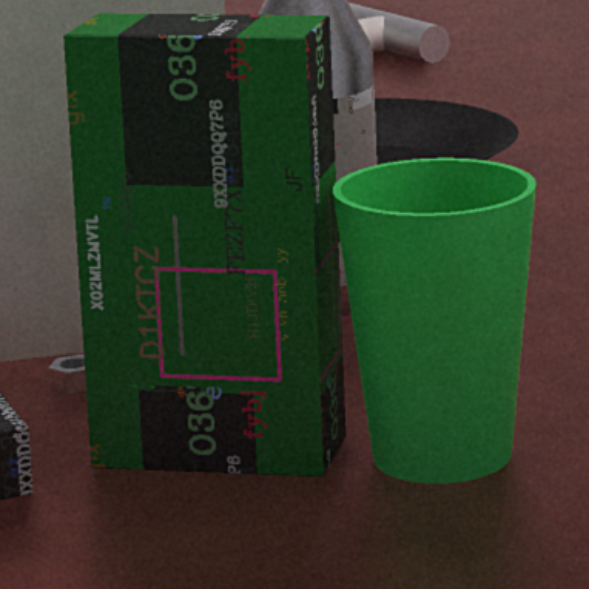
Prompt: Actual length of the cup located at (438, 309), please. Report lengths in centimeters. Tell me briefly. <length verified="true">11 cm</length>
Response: The longest visible dimension of the cup located at (438, 309) is 11 cm.

